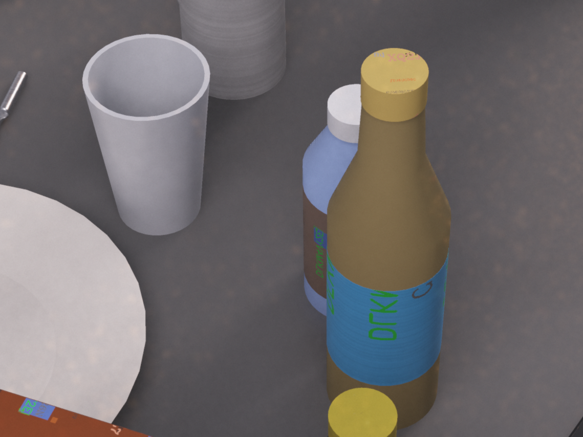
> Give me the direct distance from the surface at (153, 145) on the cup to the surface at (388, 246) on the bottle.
approx. 189 mm
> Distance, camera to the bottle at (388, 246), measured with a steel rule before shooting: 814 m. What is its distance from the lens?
It looks closer to 814 mm, so I'd double-check that 814 m.
